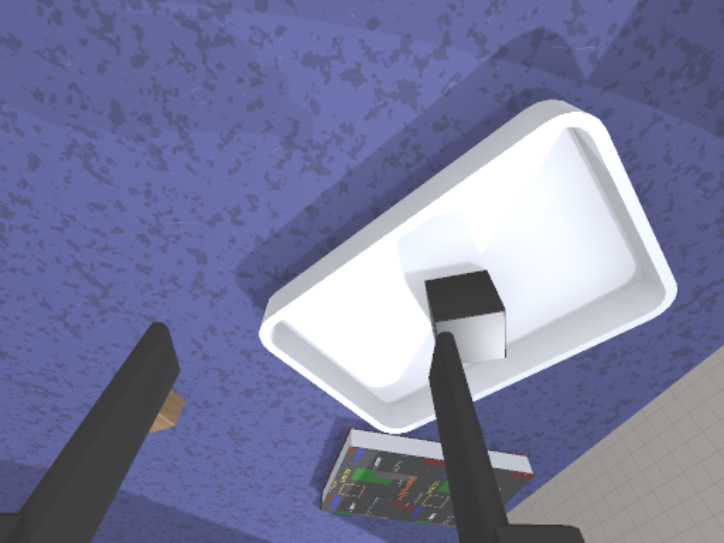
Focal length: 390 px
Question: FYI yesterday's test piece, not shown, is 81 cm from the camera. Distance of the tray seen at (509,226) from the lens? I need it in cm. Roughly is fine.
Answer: Depth: 27 cm.

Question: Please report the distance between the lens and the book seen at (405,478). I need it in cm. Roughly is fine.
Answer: About 43 cm.

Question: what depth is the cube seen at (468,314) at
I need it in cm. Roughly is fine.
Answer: Around 26 cm.

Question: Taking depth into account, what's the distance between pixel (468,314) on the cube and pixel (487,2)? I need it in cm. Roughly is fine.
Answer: Straight line: 18 cm.

